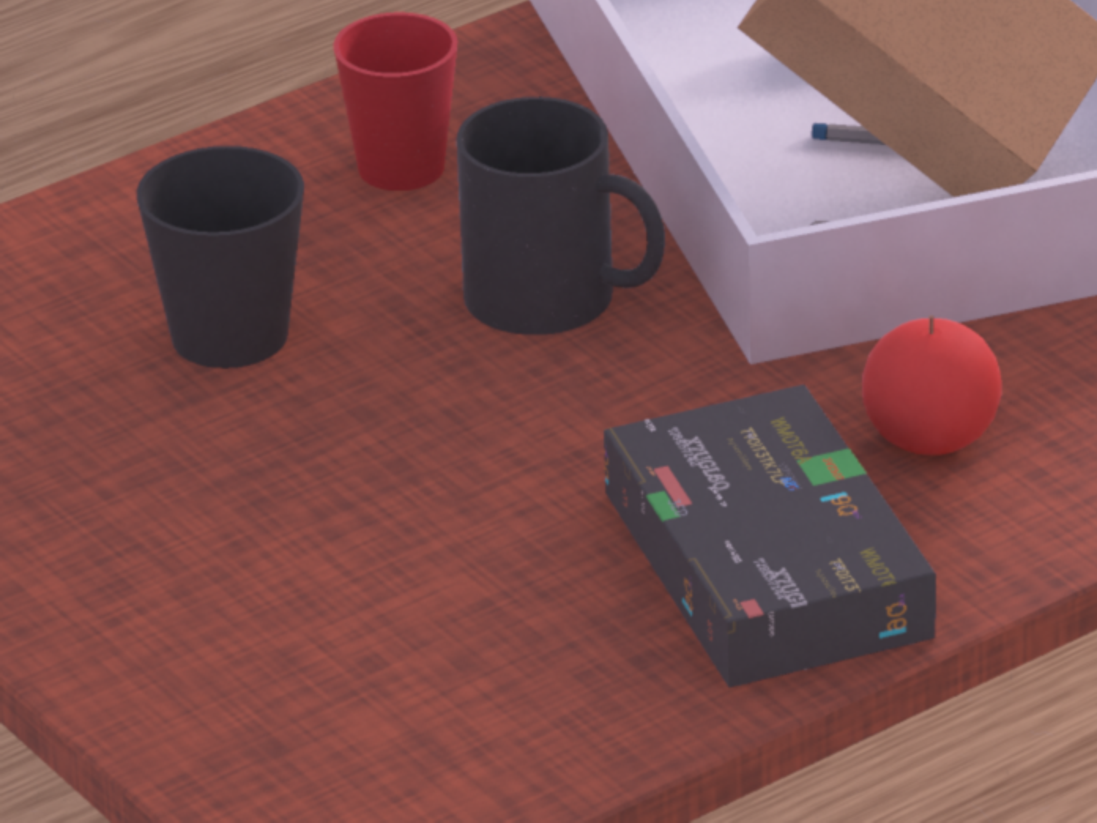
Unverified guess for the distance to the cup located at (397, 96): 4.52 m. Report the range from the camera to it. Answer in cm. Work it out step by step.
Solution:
Real span ≈ 9.8 cm
Opposite edges: (394, 13), (394, 189)
Span in the image = 189 − 13 = 176 px
Focal length ≈ 6720 px
Distance from the camera = focal length × real span ÷ span in the image = 6720 × 9.8 ÷ 176 = 374.2 cm
